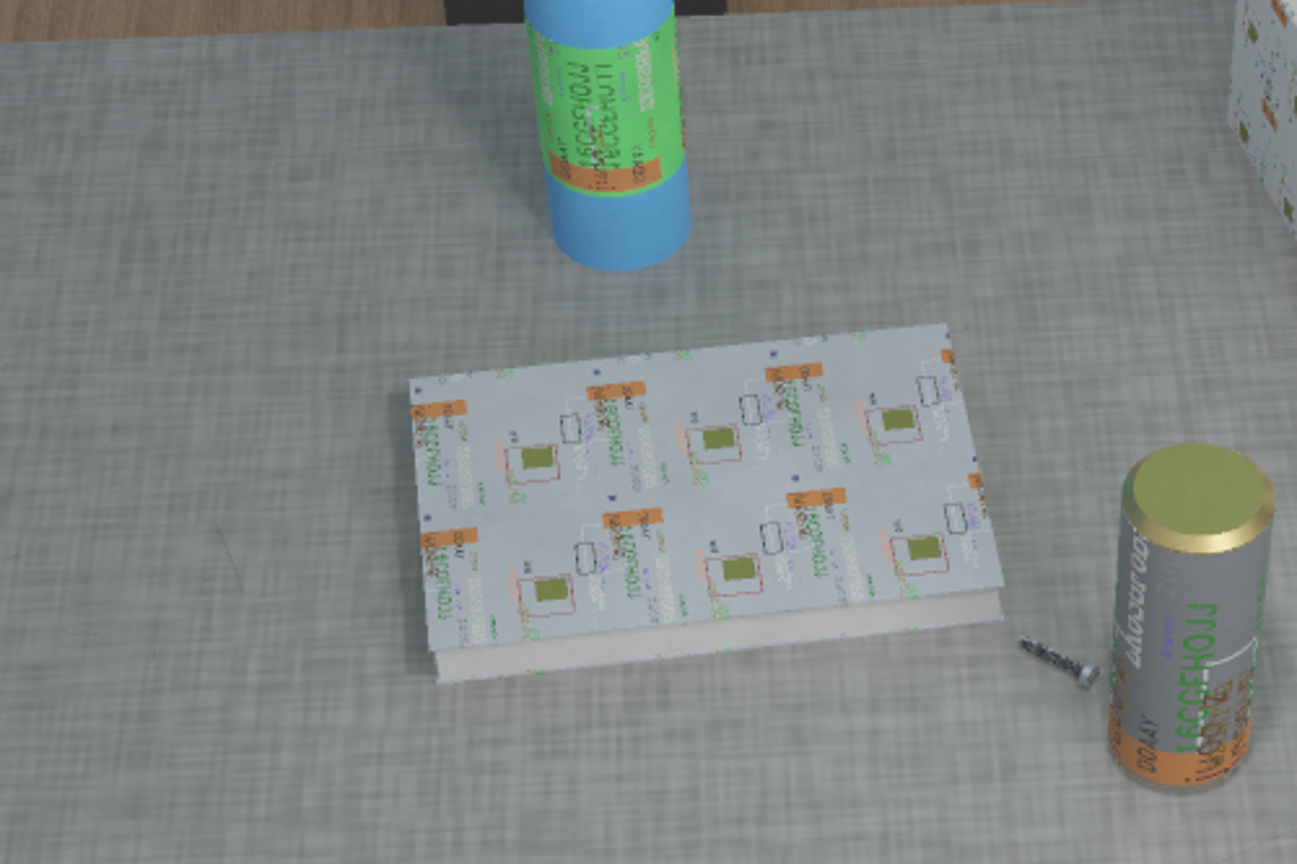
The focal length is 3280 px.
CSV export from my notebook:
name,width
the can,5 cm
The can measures 5 cm across.
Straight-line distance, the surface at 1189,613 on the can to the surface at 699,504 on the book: 23 cm.
